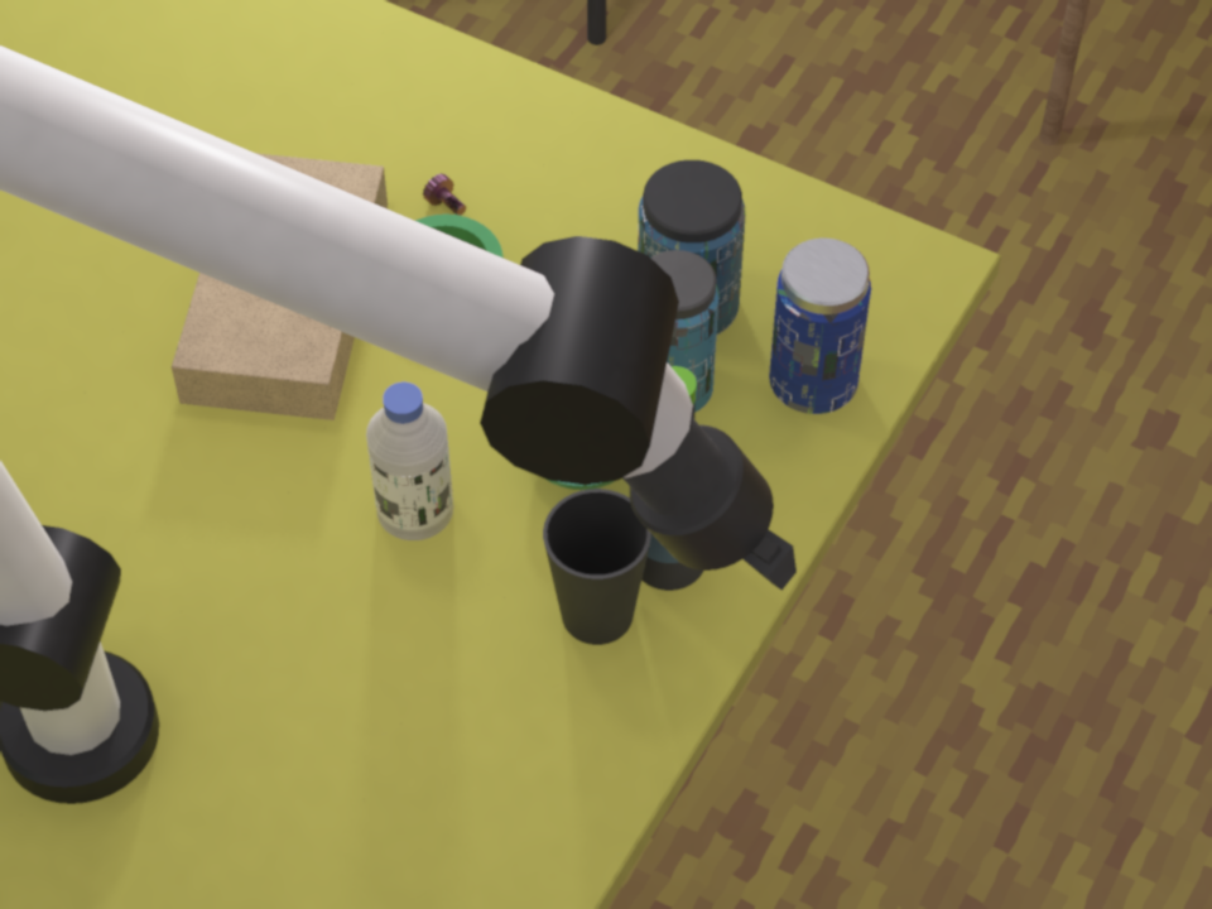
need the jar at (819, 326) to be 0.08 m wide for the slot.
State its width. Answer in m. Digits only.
0.07

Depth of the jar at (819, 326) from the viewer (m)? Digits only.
1.93

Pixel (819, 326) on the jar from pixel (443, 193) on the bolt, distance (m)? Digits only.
0.4

